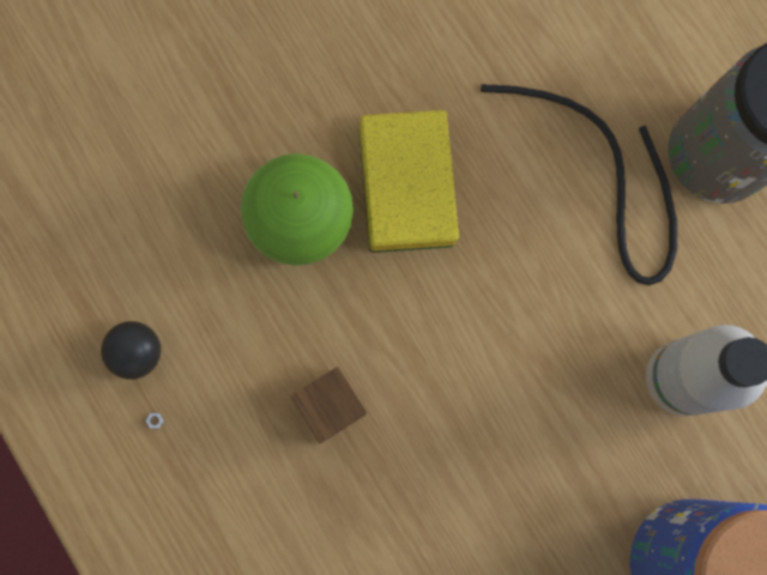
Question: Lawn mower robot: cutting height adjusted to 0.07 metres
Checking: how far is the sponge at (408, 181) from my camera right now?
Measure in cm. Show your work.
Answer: Actual size ~ 9.7 cm
Opposite edges: (403, 113), (414, 249)
Apparent size = sqrt((414 - 403)**2 + (249 - 113)**2) = 136 px
Focal length ~ 1070 px
Depth = focal length * actual size / apparent size = 1070 * 9.7 / 136 = 76.3 cm
